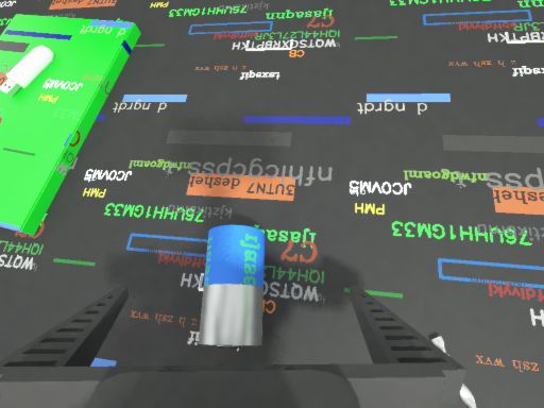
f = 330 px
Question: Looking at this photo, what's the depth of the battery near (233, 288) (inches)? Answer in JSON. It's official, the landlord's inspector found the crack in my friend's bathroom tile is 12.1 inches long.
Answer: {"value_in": 6.6}

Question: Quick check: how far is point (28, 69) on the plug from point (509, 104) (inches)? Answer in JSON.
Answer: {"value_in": 14.4}

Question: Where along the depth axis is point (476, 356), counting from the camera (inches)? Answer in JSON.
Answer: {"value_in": 6.6}

